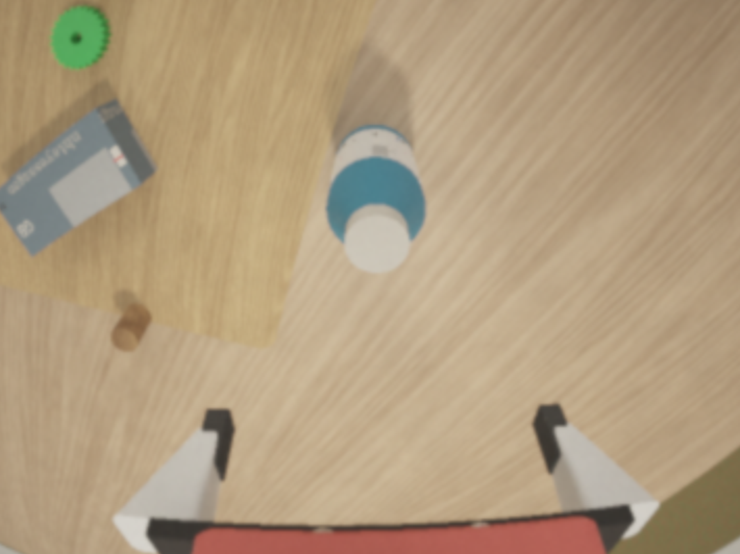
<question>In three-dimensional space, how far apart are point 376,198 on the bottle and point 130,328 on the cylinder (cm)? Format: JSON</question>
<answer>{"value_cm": 25.6}</answer>
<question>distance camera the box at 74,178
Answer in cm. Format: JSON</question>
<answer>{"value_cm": 29.5}</answer>
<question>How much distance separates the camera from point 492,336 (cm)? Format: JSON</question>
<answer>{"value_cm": 41.4}</answer>
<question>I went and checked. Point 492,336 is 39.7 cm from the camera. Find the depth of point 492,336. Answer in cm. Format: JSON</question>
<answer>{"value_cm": 39.7}</answer>
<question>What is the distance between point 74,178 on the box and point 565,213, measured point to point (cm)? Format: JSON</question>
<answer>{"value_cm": 35.1}</answer>
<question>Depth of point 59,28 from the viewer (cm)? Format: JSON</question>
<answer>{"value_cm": 24.6}</answer>
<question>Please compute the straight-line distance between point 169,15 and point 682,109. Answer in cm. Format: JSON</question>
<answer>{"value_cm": 35.3}</answer>
